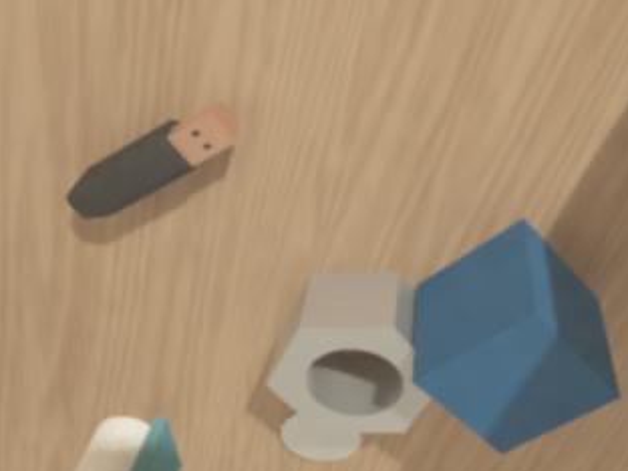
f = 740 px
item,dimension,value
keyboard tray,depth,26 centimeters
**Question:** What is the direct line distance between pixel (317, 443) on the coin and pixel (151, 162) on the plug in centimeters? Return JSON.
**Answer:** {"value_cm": 10.9}

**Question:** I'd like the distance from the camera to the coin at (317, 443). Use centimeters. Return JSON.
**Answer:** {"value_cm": 23}

